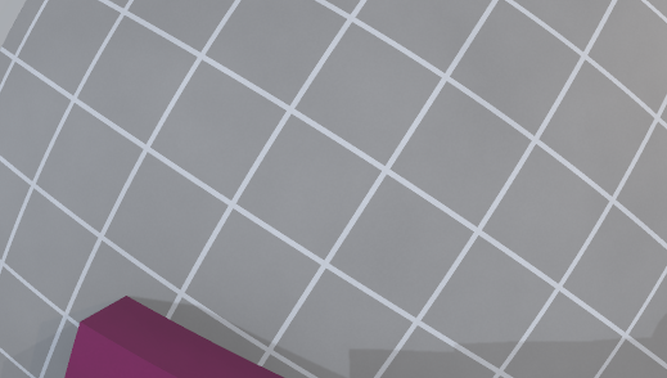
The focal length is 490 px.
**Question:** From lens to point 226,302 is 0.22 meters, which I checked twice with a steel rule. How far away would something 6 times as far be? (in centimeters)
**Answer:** 132 cm.

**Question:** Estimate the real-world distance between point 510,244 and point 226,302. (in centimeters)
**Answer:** About 13.3 cm.

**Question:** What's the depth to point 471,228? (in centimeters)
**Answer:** About 21.3 cm.

